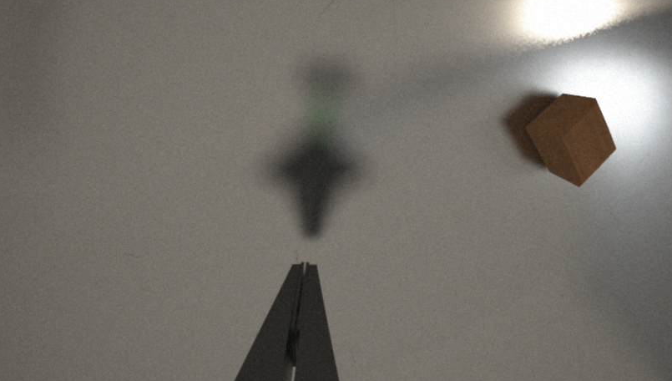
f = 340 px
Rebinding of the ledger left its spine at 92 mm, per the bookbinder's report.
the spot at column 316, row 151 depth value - 137 mm.
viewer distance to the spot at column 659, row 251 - 161 mm.
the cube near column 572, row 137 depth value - 110 mm.
